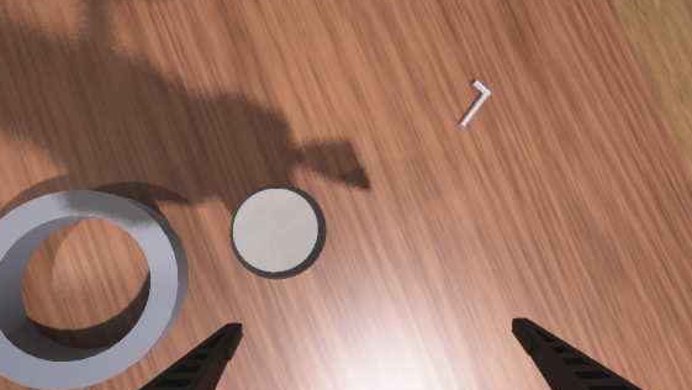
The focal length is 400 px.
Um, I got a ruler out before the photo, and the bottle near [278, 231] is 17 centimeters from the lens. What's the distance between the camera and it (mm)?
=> 170 millimeters
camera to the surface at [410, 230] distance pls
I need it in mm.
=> 319 millimeters
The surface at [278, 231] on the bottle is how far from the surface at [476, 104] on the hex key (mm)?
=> 235 millimeters
